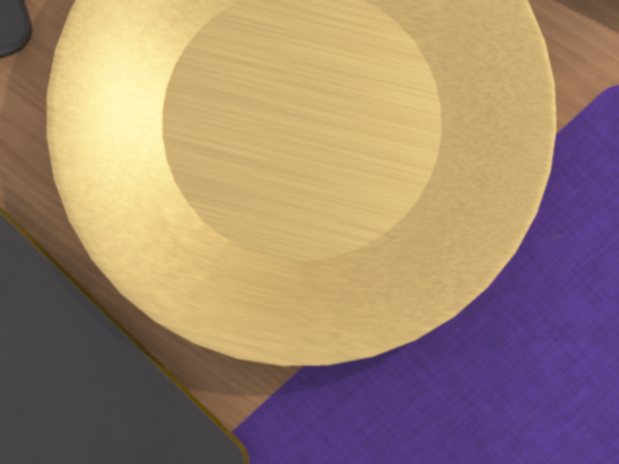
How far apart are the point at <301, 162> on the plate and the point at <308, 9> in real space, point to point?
65 mm
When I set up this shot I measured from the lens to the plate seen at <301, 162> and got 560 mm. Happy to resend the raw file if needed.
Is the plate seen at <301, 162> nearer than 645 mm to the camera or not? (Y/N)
Y
